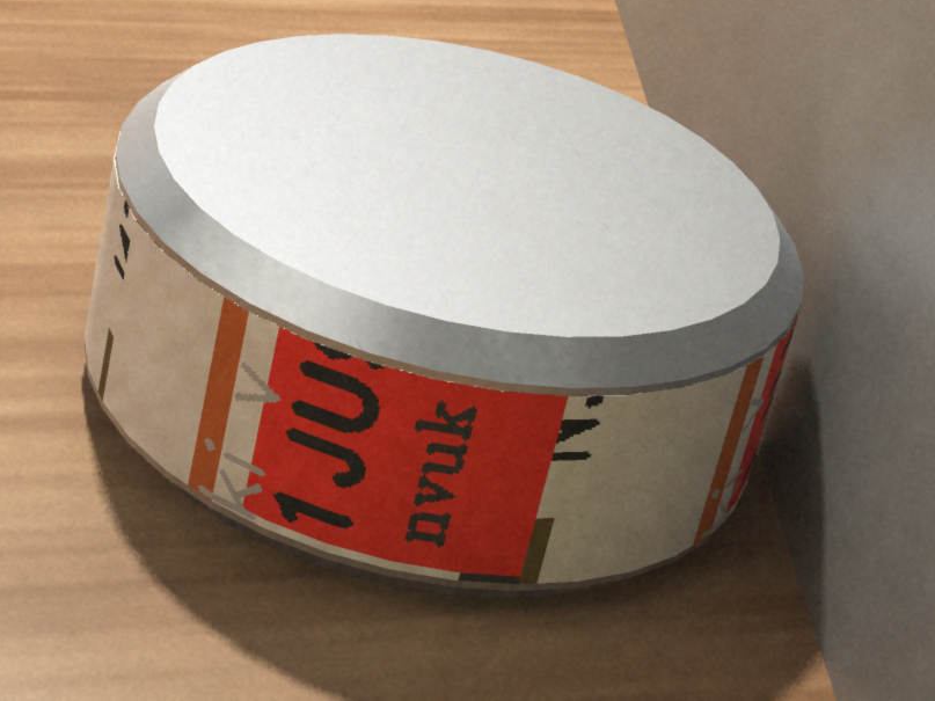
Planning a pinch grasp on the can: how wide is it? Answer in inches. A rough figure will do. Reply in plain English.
The can measures 3 inches across.

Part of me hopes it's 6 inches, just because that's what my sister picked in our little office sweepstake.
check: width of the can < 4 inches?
yep

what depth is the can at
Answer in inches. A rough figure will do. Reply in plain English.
Along the camera's viewing axis, the can is 11 inches out.

